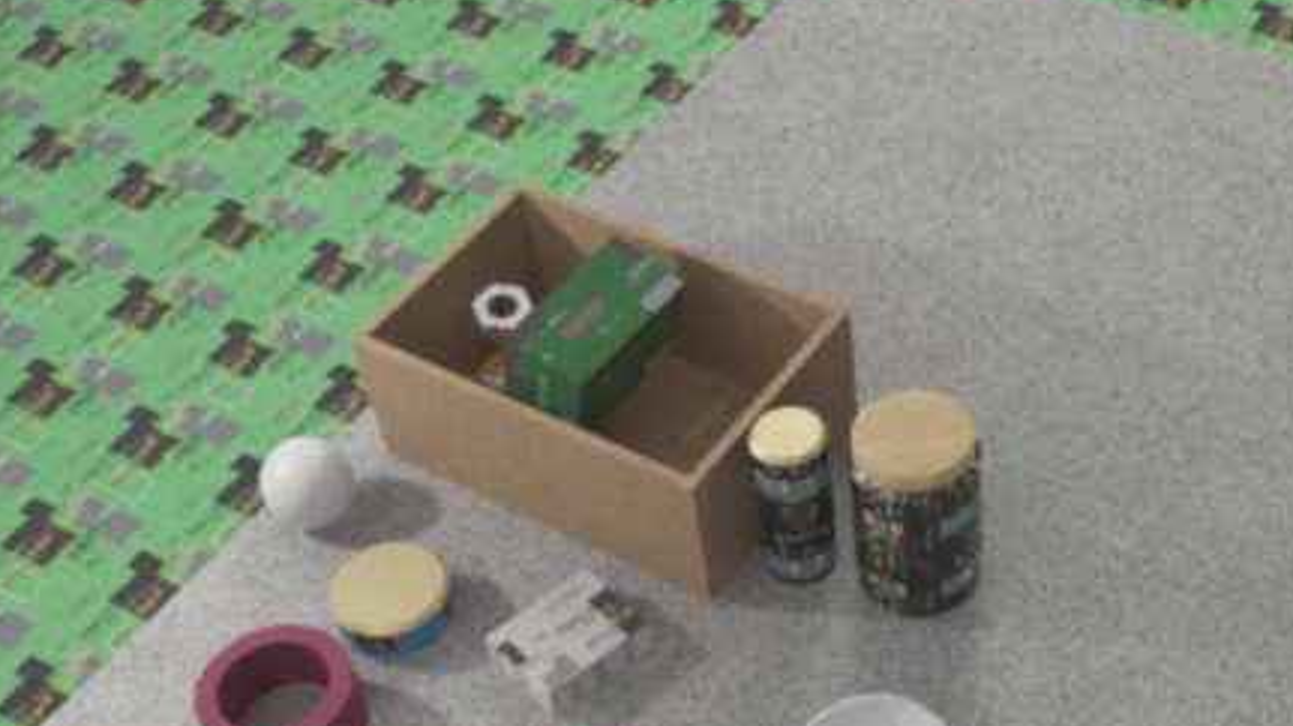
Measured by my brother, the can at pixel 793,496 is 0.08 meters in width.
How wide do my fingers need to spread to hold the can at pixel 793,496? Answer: 0.08 meters
